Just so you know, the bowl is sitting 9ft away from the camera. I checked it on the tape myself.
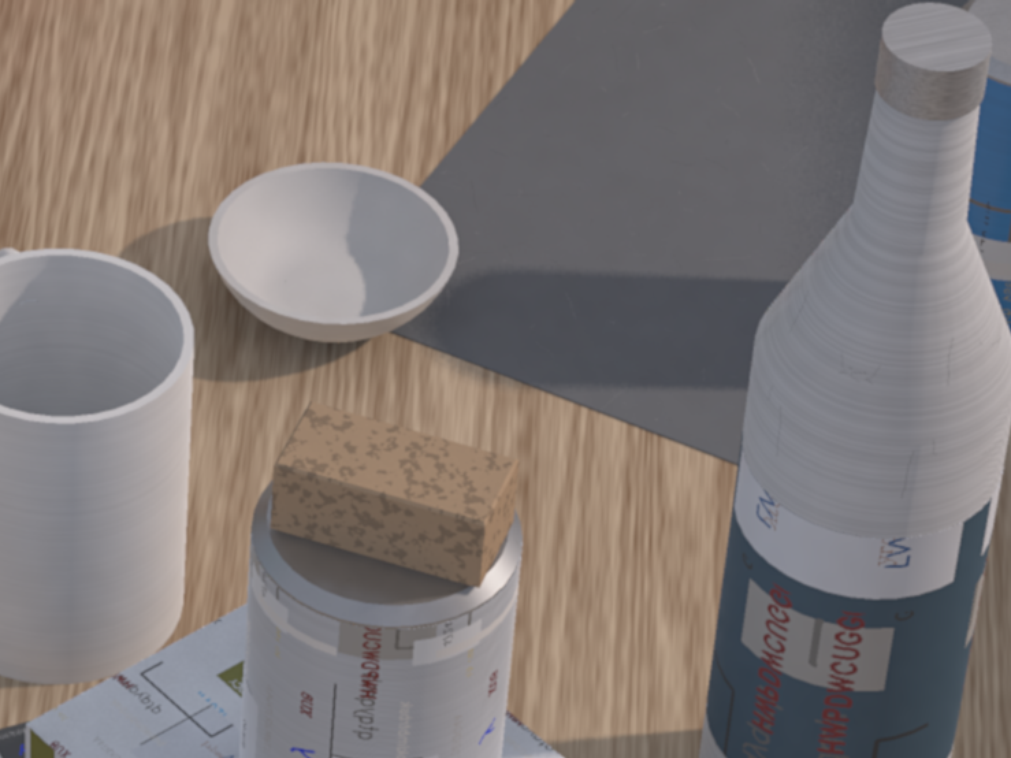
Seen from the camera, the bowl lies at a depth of 9ft.
